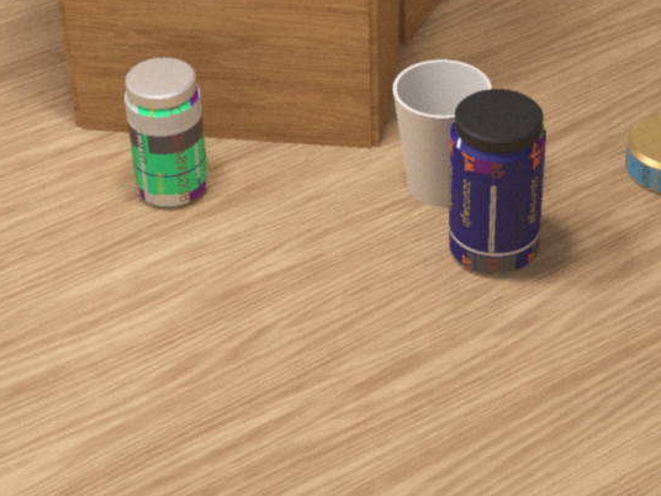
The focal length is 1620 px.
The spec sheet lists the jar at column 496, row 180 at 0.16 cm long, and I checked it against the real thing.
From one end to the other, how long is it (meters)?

0.16 cm can't be right. It looks like about 0.16 metres.

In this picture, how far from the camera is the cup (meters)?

1.43 metres.

